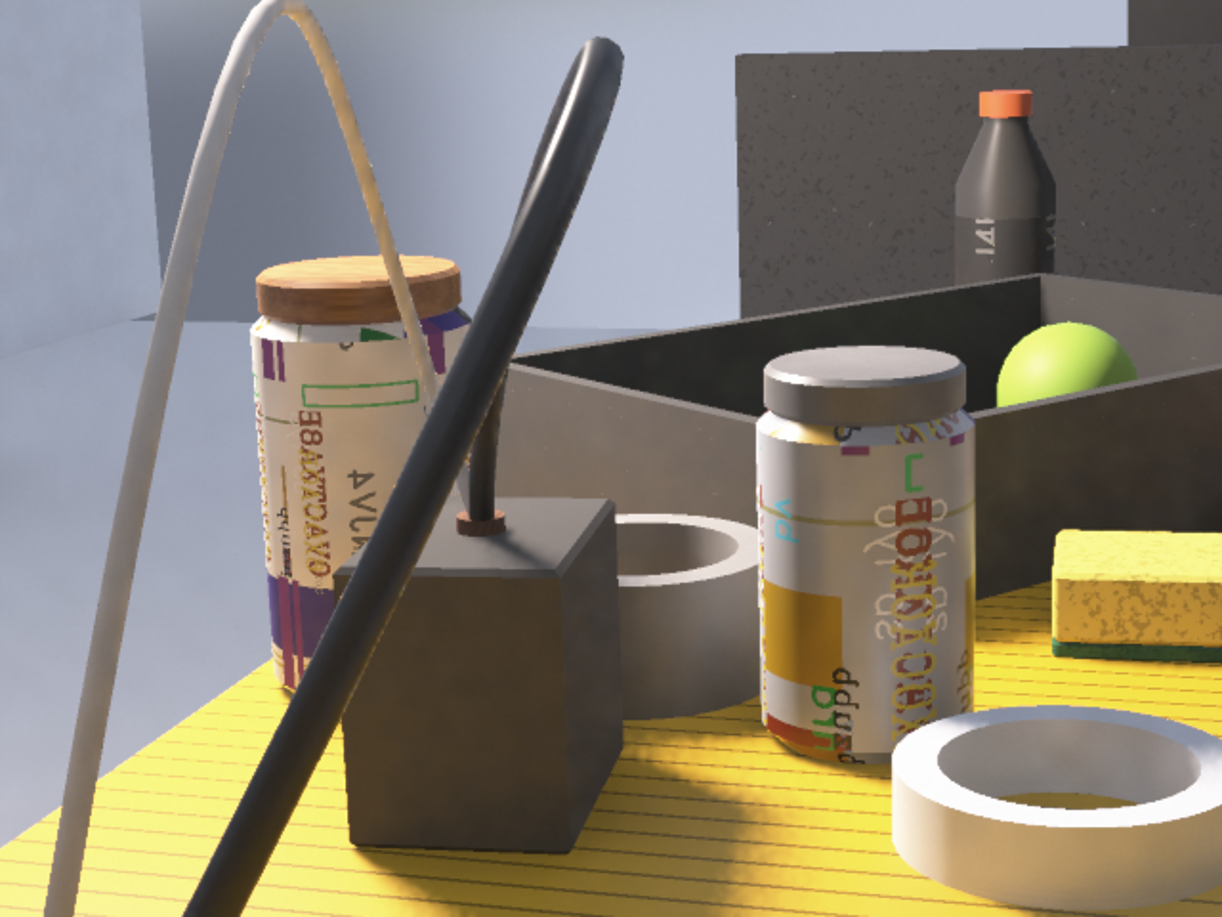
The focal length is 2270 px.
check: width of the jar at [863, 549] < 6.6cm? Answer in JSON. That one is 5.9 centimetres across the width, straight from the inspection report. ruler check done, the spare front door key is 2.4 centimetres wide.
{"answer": true}
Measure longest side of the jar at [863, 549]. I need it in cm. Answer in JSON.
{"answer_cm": 11.7}
